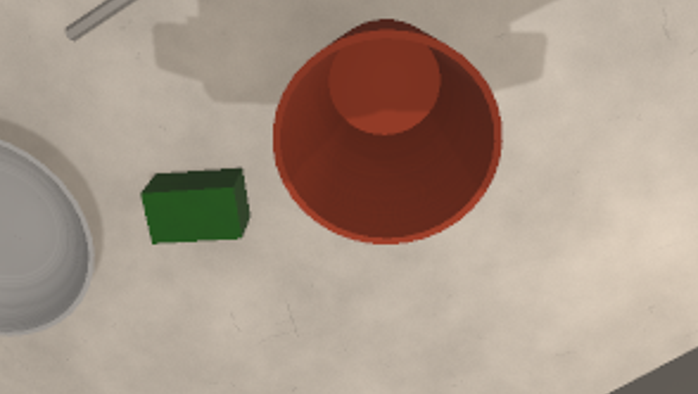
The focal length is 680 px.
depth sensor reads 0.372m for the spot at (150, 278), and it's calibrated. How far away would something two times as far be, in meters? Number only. 0.744
